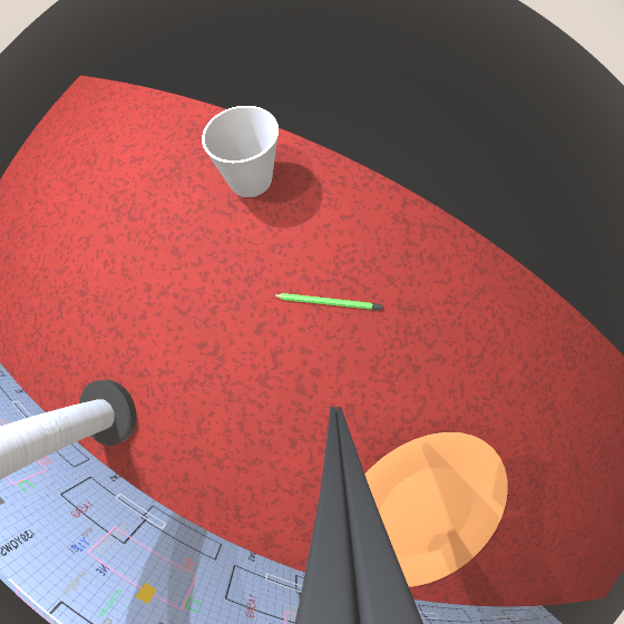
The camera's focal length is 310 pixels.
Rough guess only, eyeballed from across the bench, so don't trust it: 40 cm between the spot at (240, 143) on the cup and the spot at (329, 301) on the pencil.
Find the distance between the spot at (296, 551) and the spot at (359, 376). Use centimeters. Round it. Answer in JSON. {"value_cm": 27}
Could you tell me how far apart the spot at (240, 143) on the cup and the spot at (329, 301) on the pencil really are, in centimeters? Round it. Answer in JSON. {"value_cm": 24}
